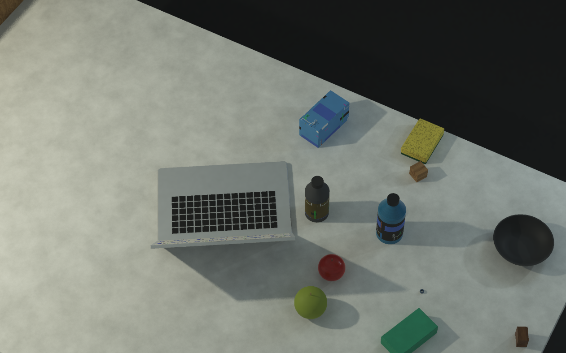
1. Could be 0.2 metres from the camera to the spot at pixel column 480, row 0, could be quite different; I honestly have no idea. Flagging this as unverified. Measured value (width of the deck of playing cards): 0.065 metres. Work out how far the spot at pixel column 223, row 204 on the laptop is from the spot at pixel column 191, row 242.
0.27 metres
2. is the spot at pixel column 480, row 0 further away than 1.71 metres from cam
Yes
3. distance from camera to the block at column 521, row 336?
2.82 metres
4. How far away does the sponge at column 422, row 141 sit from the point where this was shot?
3.15 metres
